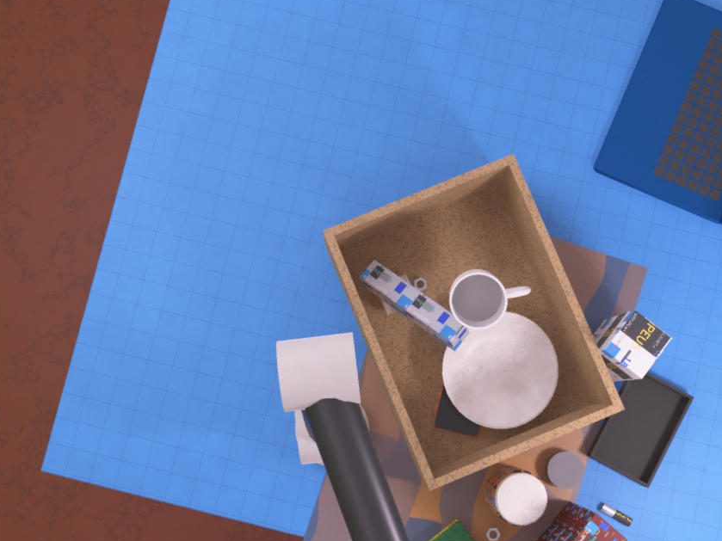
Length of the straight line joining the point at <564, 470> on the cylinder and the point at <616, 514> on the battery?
0.11 m
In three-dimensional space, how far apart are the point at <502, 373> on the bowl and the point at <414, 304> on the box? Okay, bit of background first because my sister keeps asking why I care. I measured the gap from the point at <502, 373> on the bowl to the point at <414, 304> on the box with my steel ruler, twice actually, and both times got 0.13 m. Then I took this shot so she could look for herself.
0.13 m
